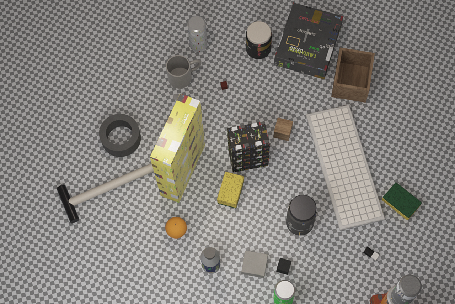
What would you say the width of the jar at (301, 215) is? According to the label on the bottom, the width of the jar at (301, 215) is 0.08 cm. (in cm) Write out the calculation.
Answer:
0.08 cm can't be right, so I'll go by the picture.
Distance ≈ 233.7 cm
Edge pixels: (287, 212), (315, 217)
Apparent size = √((315 − 287)² + (217 − 212)²) = 28 px
Focal length ≈ 880 px
Physical size = distance × apparent size / focal length = 233.7 × 28 / 880 = 7.4 cm
